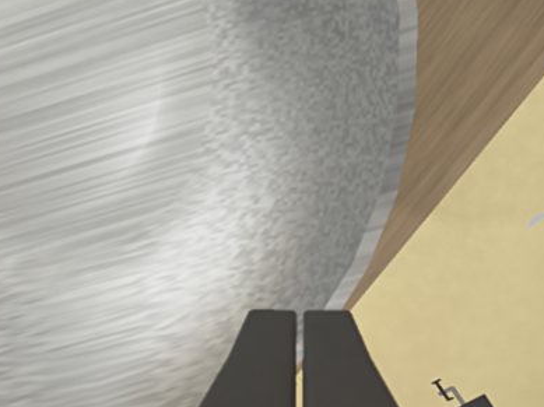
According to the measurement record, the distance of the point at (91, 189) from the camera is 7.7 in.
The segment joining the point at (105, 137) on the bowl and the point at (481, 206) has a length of 5.2 in.
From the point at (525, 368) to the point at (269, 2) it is 6.5 in.
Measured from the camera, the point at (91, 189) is 7.7 in away.
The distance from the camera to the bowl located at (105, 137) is 7.4 in.
